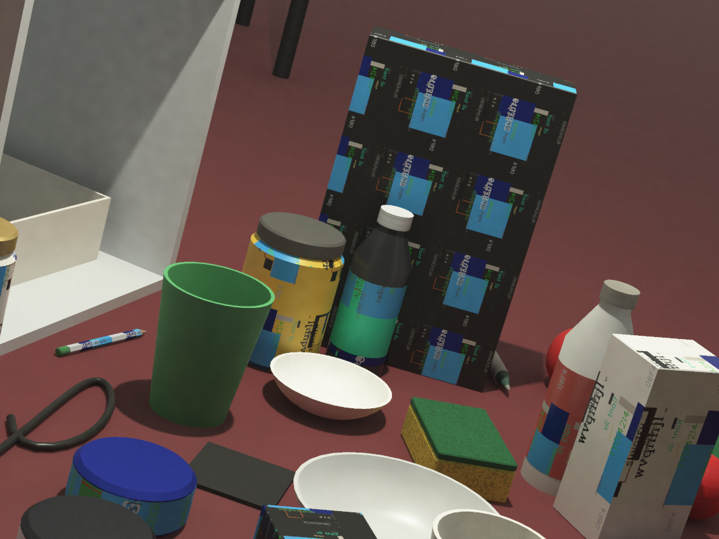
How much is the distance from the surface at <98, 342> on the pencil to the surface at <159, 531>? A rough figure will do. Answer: 12 in
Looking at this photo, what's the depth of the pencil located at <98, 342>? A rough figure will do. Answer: 52 in
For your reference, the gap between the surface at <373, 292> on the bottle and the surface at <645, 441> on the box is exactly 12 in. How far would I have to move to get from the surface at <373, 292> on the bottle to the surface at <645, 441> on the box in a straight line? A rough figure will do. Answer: 12 in
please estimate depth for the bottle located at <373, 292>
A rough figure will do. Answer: 56 in
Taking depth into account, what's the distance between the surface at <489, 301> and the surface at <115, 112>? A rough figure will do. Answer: 16 in
